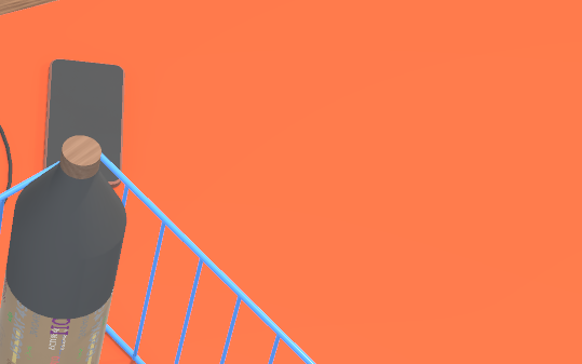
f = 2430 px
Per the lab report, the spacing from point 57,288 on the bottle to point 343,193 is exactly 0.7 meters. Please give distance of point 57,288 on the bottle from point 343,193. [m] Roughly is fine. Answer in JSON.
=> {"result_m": 0.7}
